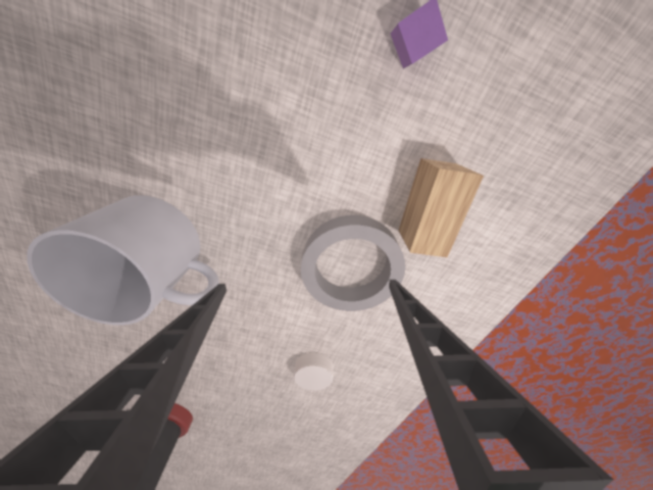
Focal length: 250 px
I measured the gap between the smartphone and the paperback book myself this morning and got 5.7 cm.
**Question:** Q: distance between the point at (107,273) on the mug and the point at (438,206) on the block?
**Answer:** 31.1 cm

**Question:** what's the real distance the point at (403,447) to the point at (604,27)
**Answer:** 232.7 cm

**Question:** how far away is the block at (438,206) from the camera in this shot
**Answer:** 19.1 cm

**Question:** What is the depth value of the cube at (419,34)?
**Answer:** 15.6 cm

